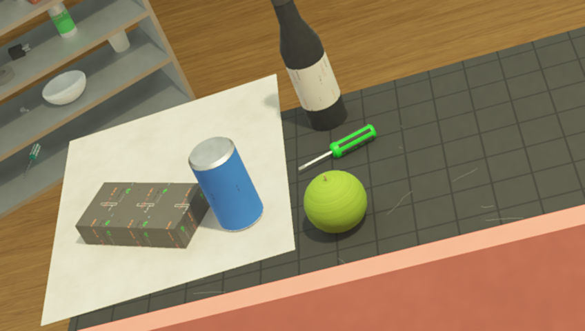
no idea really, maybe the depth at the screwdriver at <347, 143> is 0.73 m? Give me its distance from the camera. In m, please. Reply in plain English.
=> Looks like 1.49 metres.
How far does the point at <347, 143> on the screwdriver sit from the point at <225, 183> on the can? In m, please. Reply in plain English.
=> Somewhere around 0.2 metres.
